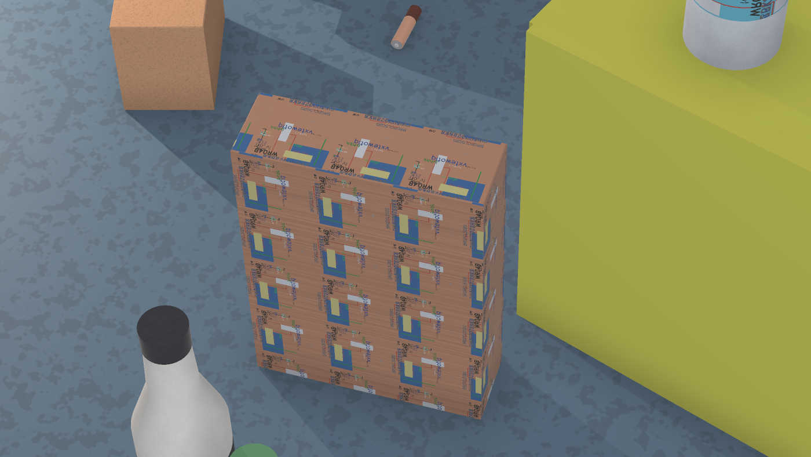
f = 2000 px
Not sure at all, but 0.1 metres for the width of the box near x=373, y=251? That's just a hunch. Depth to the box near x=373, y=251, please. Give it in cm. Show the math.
Physical span ≈ 17.9 cm
Endpoints: (240, 228), (503, 283)
Span in pixels = √((503 − 240)² + (283 − 228)²) = 269 px
Distance = focal length × physical span / span in pixels = 2000 × 17.9 / 269 = 133.1 cm
